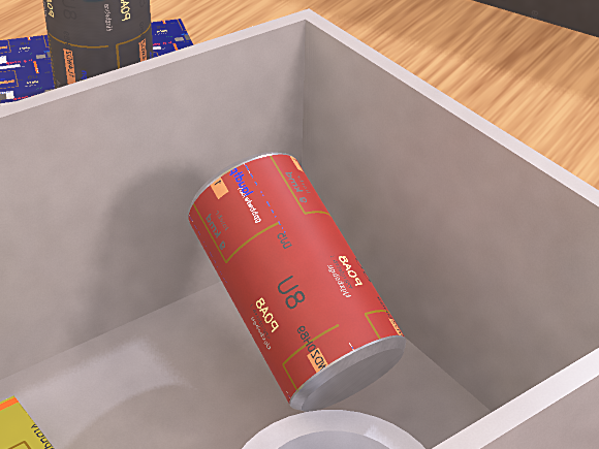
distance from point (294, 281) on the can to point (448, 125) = 11.4 cm
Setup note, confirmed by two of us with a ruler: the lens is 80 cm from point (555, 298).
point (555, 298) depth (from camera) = 80 cm
